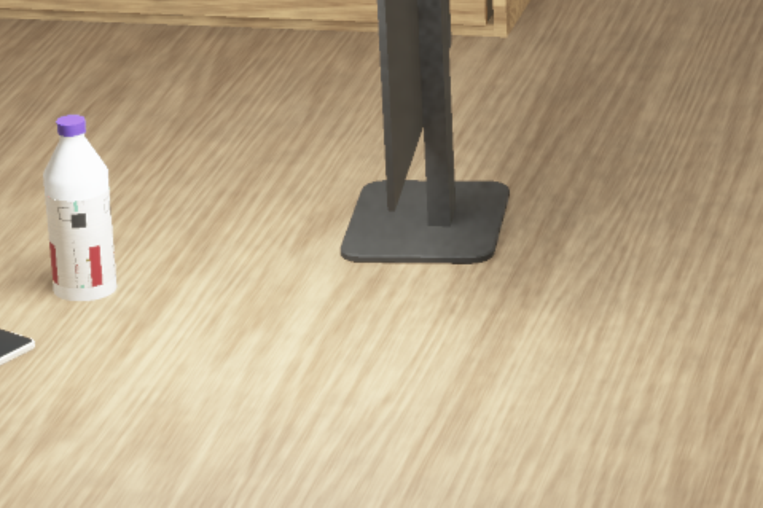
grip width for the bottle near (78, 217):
0.2 feet
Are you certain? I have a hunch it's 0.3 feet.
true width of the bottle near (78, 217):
0.2 feet
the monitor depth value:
12 feet
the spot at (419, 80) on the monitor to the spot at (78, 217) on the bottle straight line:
1.3 feet
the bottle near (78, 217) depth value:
11.7 feet
